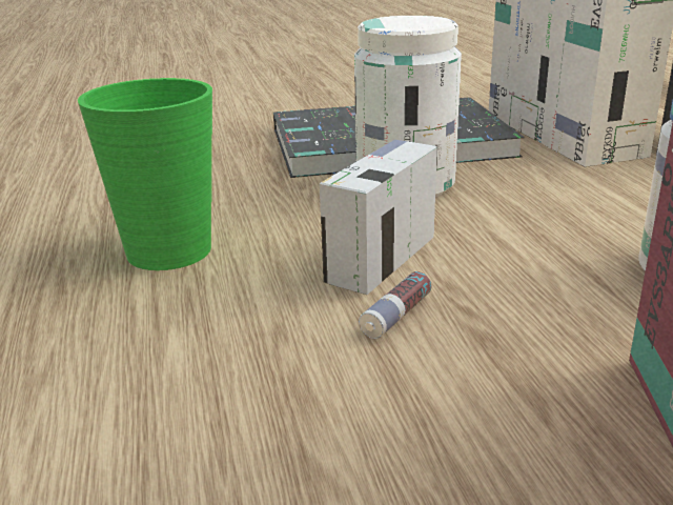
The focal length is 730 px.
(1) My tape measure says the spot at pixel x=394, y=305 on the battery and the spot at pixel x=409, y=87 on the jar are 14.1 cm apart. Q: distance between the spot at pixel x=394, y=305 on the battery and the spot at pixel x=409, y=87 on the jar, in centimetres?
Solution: 14.1 cm
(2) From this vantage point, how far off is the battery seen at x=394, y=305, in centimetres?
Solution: 29.6 cm
